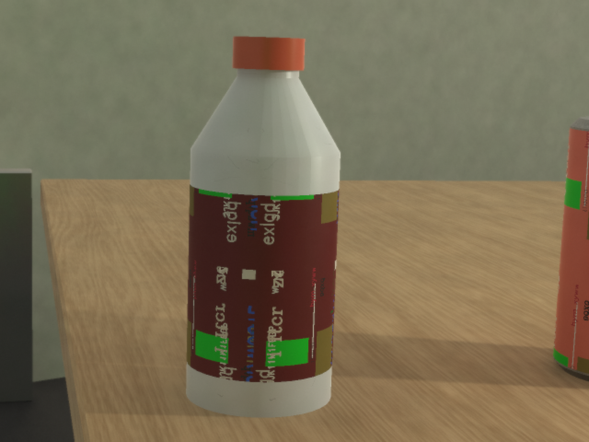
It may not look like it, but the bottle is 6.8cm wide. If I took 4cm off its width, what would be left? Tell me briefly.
That comes to 2.8cm.
